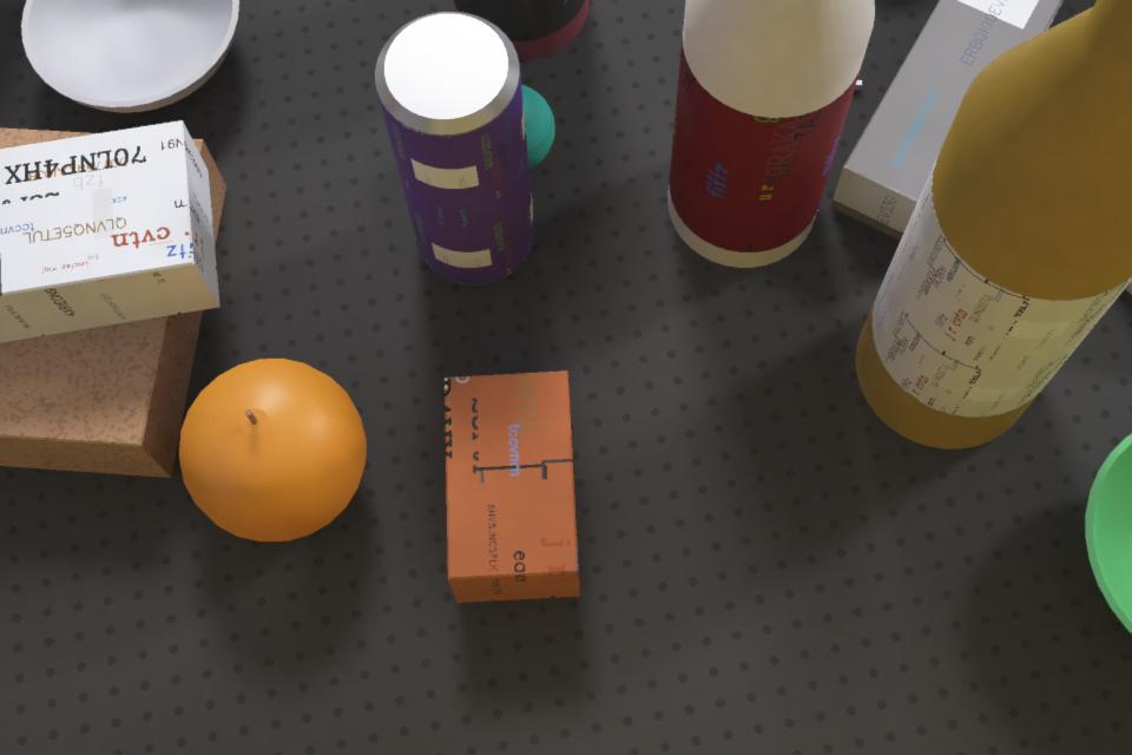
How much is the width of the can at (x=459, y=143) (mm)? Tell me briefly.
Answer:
About 51 millimetres across.
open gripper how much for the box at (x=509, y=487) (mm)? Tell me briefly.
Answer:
Looks like 49 millimetres.
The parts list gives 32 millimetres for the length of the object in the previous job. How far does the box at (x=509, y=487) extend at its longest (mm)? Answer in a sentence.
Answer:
That's around 89 millimetres.
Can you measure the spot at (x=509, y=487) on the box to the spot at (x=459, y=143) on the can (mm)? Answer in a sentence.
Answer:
I'd say 134 millimetres.
